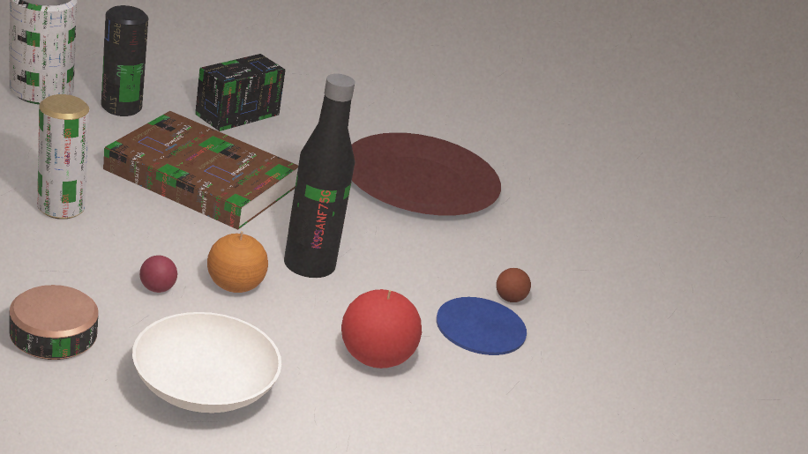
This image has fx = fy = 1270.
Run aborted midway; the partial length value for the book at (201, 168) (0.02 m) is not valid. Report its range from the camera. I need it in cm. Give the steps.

Real span ≈ 20.3 cm
Edges: (124, 136), (276, 201)
Span in pixels = √((276 − 124)² + (201 − 136)²) = 165 px
Distance = focal length × real span ÷ span in pixels = 1270 × 20.3 ÷ 165 = 156.2 cm
